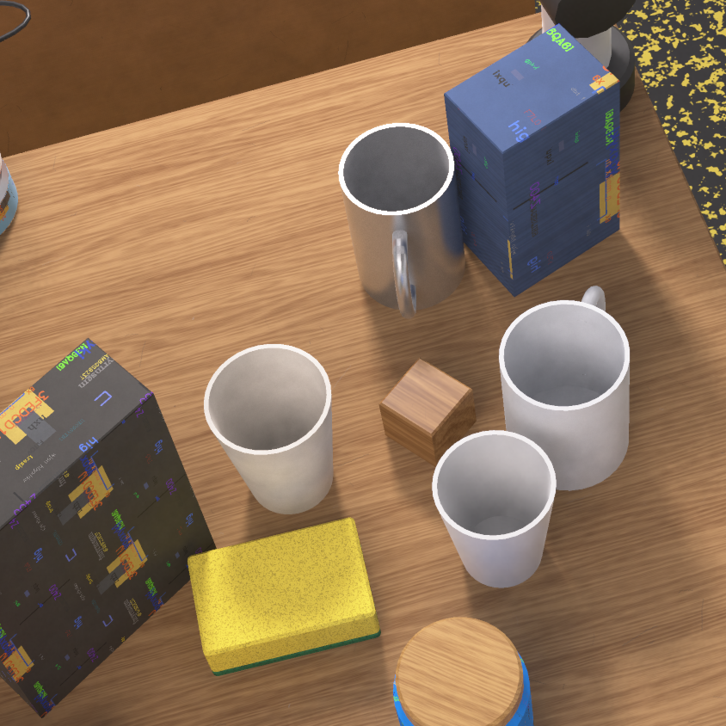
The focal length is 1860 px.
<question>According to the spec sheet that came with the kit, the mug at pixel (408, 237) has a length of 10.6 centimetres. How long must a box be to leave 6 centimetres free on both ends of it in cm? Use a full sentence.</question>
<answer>That would be 22.6 centimetres.</answer>
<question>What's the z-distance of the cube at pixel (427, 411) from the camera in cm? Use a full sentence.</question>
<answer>The distance between the lens and the cube at pixel (427, 411) is 97.1 centimetres.</answer>
